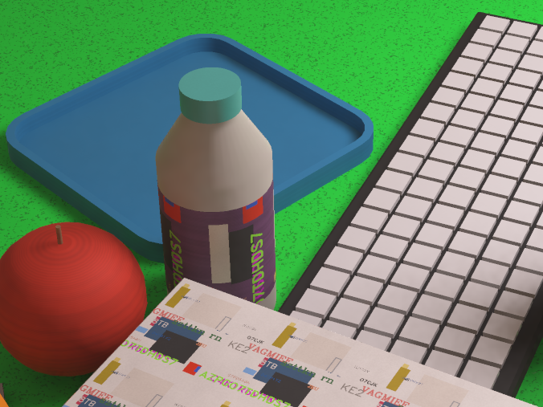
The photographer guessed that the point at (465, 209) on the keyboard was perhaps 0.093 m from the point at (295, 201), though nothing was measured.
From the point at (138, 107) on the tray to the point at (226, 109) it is 0.242 m.
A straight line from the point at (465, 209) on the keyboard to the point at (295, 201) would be 0.101 m long.
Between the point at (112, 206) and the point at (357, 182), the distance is 0.145 m.
